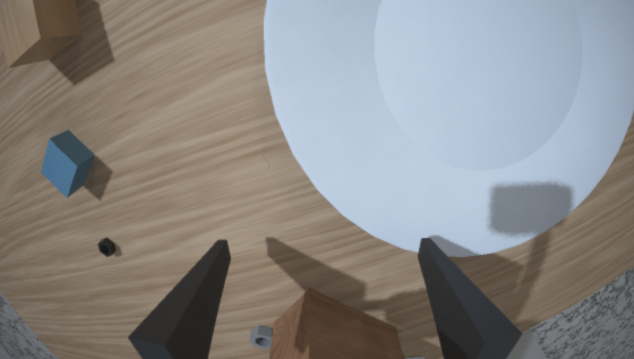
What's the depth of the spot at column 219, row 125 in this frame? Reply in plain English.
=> 169 millimeters from the camera.
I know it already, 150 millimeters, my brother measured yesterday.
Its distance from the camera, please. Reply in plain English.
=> 150 millimeters from the camera.
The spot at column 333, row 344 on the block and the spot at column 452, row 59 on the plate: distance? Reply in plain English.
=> 162 millimeters
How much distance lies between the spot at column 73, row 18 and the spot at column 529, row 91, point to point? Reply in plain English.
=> Straight line: 249 millimeters.
